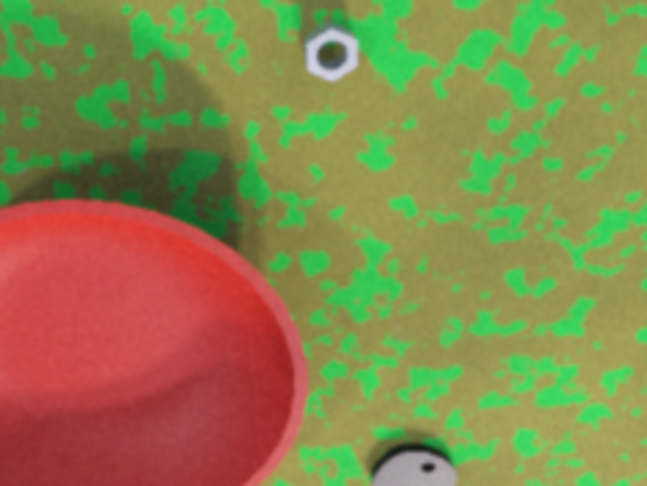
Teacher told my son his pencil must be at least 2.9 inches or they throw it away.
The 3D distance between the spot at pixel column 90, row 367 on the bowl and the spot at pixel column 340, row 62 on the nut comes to 4 inches.
